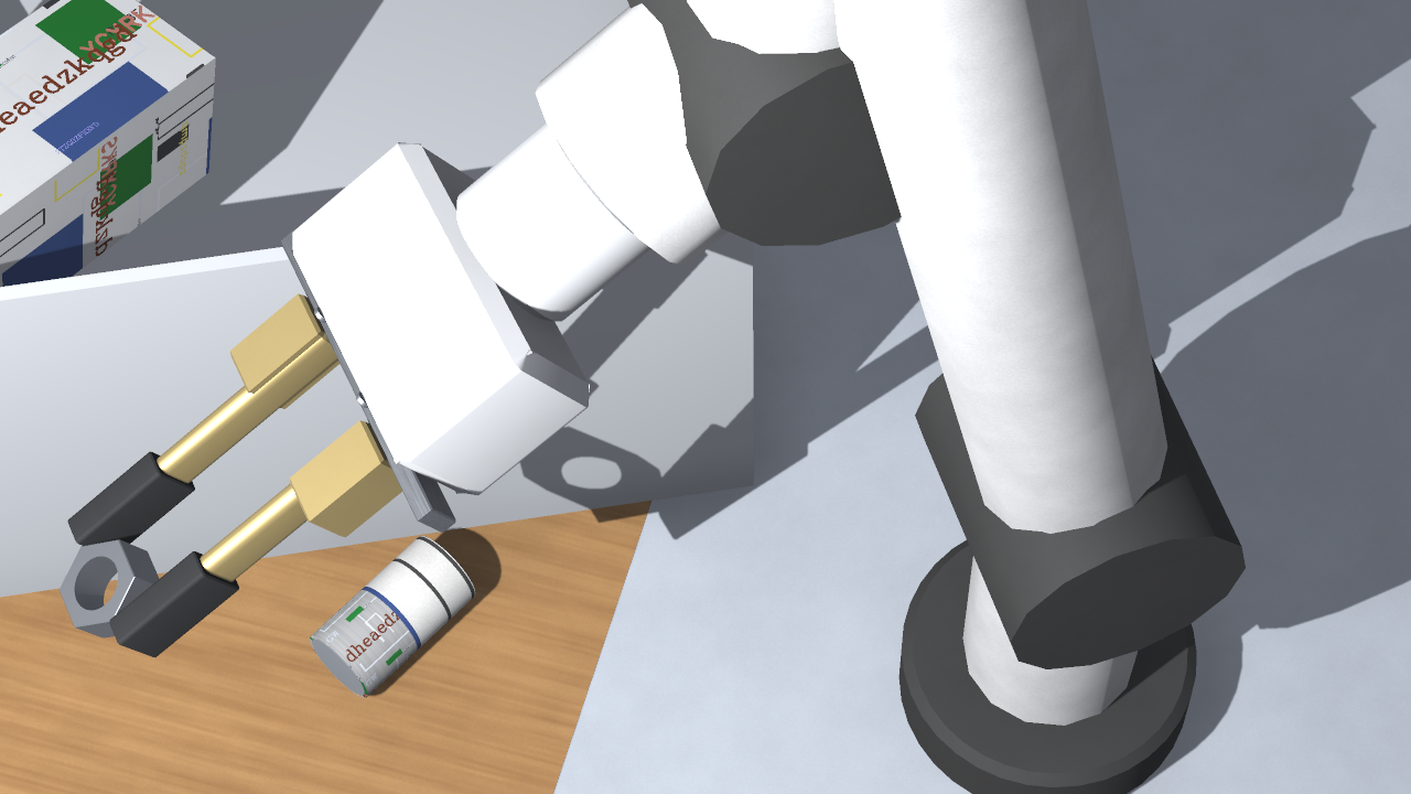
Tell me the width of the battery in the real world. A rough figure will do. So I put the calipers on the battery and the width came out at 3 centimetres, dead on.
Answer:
3 centimetres
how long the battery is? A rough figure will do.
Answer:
6 centimetres
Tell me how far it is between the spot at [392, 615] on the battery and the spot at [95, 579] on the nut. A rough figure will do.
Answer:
27 centimetres
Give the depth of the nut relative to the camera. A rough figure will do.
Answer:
90 centimetres
